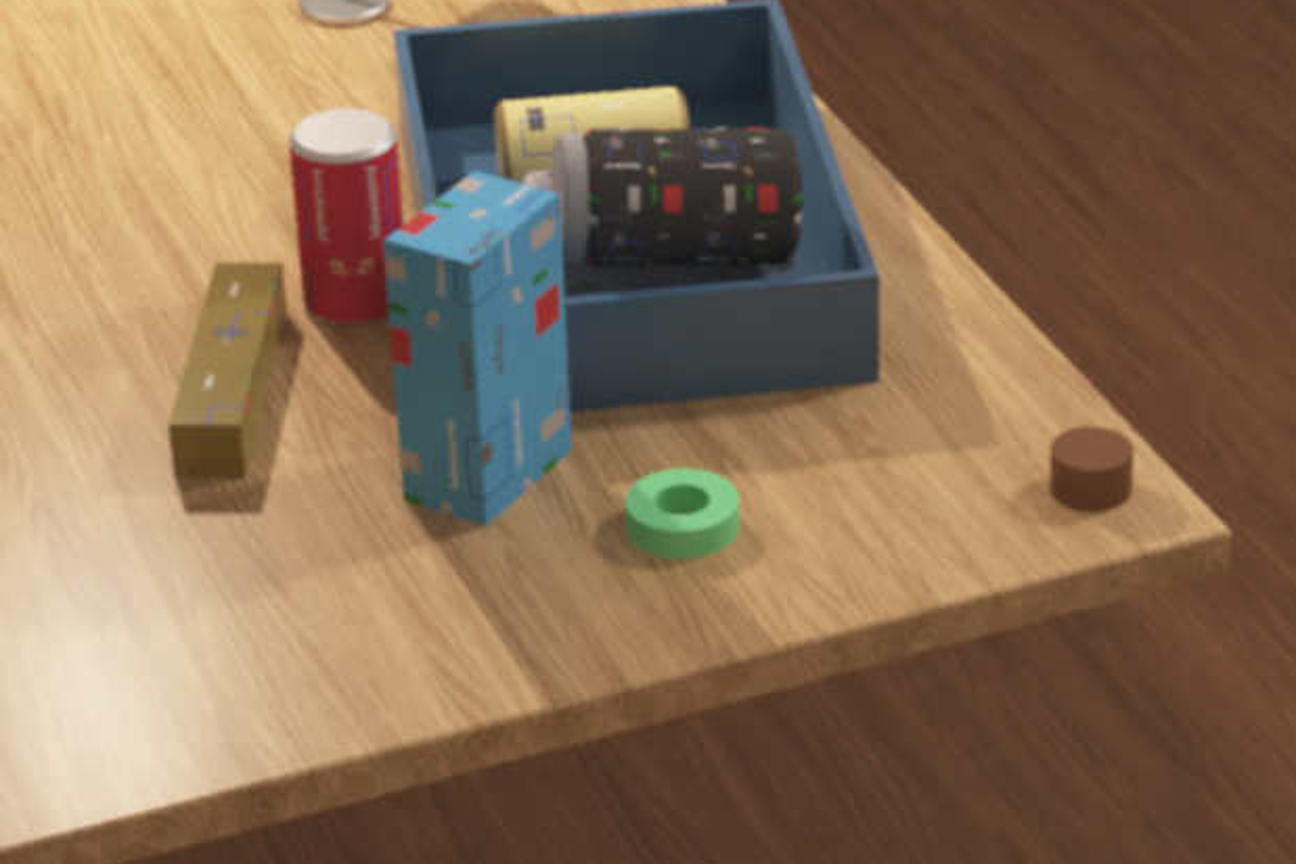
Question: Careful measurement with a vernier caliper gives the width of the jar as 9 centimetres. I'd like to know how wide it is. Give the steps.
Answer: Physical span = 9.0 cm, as given
So the width is 9.0 cm.
